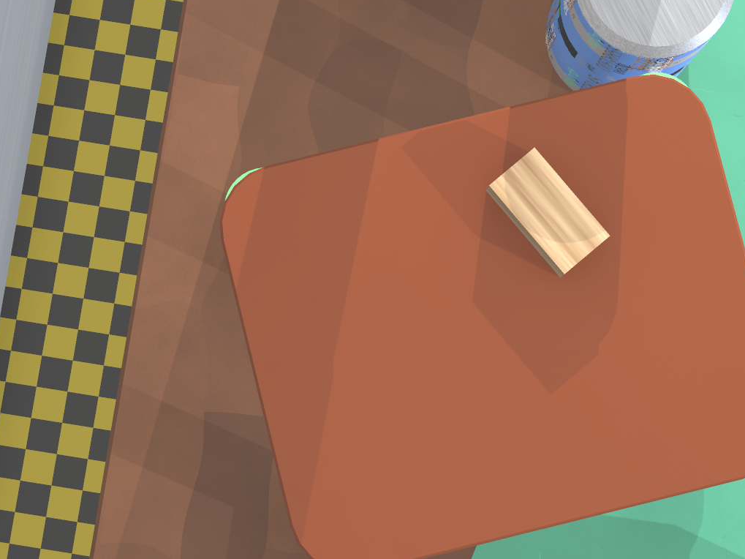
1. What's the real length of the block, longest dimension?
It measures roughly 41 millimeters.
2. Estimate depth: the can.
It's about 841 millimeters away.
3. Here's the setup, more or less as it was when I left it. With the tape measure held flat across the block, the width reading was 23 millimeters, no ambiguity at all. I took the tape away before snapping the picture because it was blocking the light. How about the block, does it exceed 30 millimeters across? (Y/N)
N.
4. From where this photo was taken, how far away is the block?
741 millimeters.
